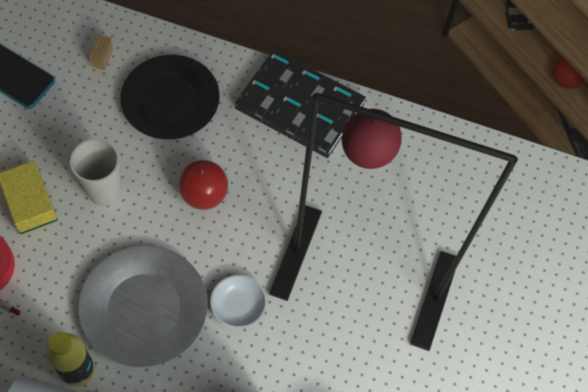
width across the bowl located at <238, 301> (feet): 0.3
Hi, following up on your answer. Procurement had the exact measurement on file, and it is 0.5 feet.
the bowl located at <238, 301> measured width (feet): 0.5
